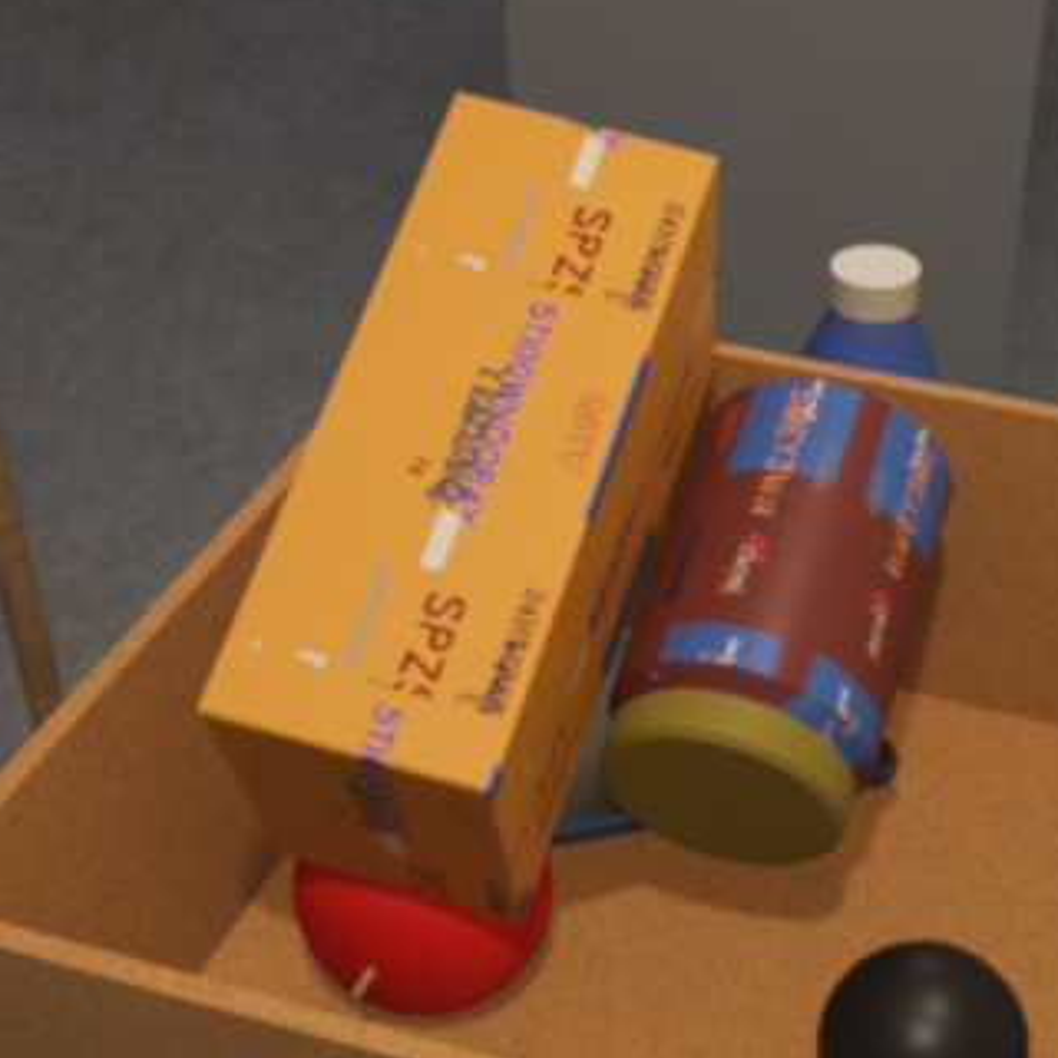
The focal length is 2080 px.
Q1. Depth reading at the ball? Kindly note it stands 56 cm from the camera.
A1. 56 cm

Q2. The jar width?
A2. roughly 7.5 cm

